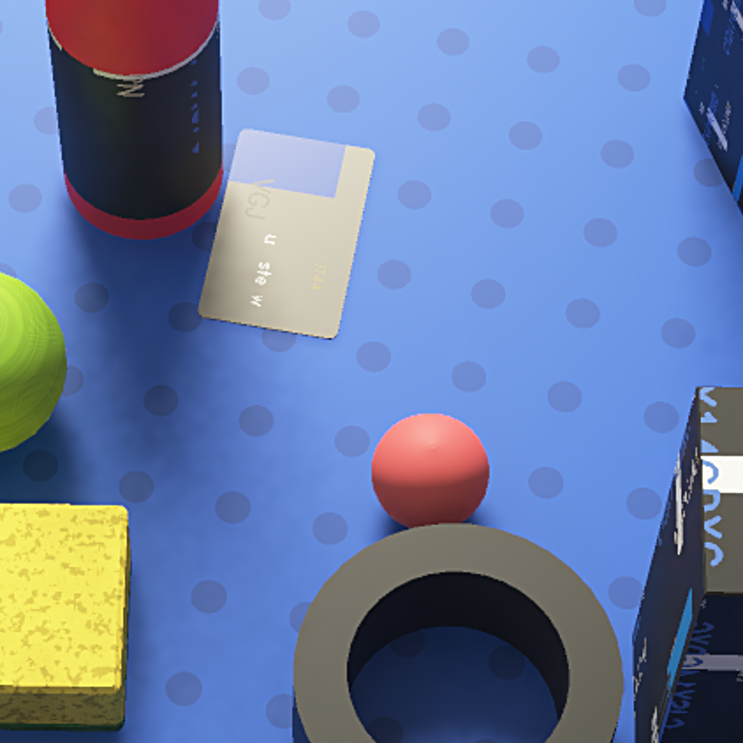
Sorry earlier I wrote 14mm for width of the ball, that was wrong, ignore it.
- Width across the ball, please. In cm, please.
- about 4.2 cm
